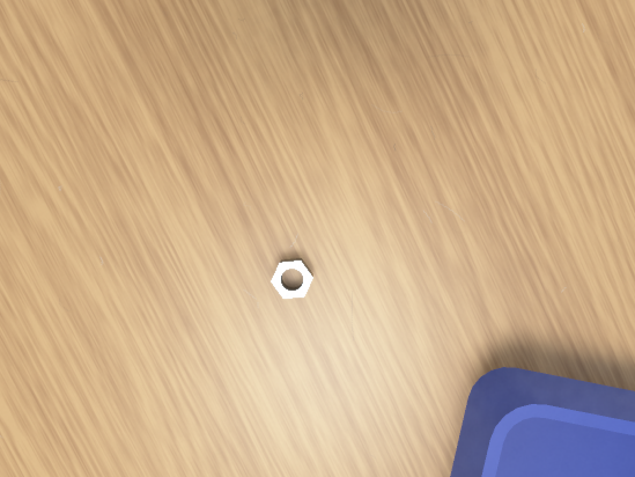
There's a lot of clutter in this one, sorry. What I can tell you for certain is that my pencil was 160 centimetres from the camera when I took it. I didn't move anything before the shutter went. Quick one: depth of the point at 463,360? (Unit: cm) 38.4
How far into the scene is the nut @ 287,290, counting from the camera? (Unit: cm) 37.2
